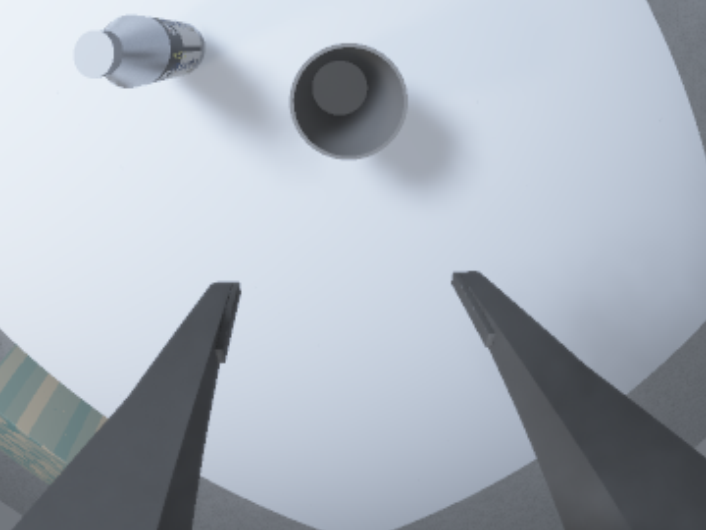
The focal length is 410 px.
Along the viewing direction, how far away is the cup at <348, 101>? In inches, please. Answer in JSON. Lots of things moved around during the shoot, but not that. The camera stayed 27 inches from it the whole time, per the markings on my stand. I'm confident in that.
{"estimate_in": 27}
